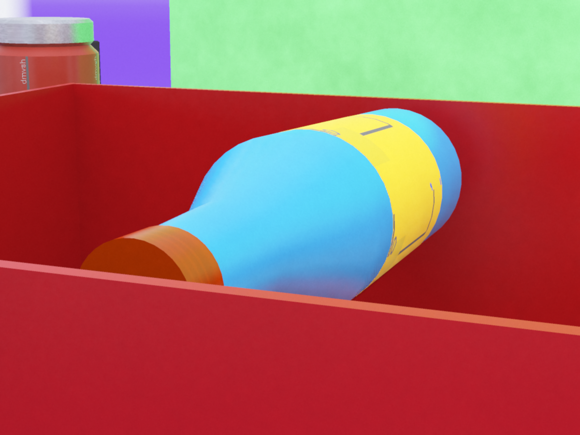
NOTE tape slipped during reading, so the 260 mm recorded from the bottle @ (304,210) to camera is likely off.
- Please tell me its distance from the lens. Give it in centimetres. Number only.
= 28.2
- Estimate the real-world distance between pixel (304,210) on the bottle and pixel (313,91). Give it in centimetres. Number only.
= 73.7
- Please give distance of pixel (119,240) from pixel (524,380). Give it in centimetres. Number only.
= 10.4
